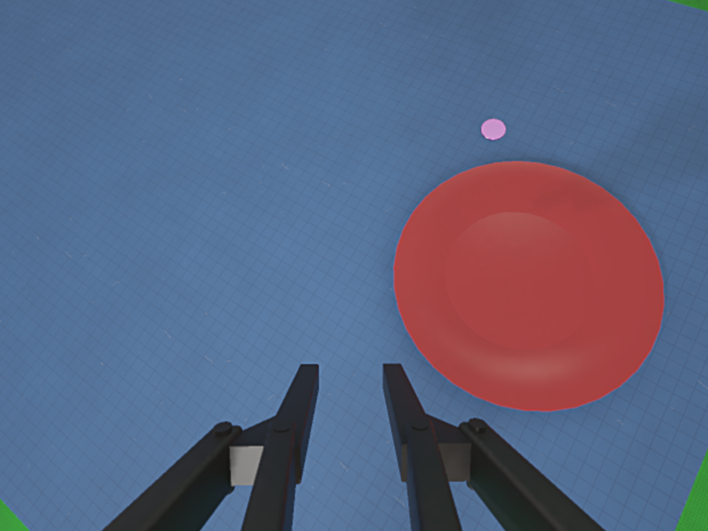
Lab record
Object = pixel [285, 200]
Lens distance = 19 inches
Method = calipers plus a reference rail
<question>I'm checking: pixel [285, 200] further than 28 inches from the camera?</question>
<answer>Nope.</answer>
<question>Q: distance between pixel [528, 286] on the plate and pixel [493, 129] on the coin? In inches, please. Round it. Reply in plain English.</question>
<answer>Pixel [528, 286] on the plate and pixel [493, 129] on the coin are 9 inches apart.</answer>
